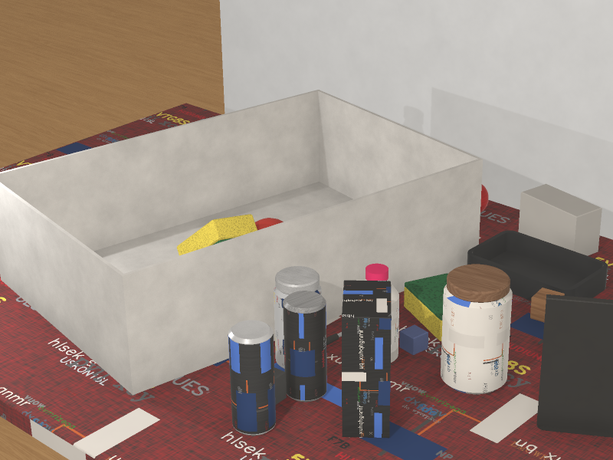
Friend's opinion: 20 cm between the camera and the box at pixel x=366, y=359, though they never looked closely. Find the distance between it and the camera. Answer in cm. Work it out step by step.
Actual span ≈ 18.7 cm
Opposite edges: (366, 280), (366, 437)
Span in the image = 437 - 280 = 157 px
Focal length ≈ 1260 px
Distance from the camera = focal length · actual span / span in the image = 1260 · 18.7 / 157 = 150.1 cm
